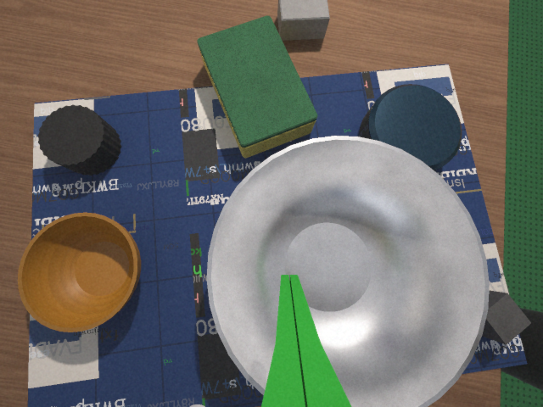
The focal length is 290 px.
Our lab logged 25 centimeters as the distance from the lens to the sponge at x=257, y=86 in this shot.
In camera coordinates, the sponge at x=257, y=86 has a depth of 25 centimeters.
